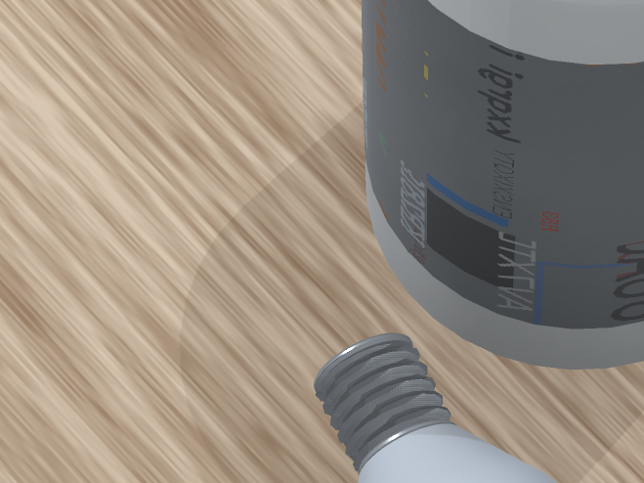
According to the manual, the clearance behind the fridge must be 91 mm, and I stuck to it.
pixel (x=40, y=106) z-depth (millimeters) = 763
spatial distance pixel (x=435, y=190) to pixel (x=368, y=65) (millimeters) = 21
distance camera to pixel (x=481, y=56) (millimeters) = 659
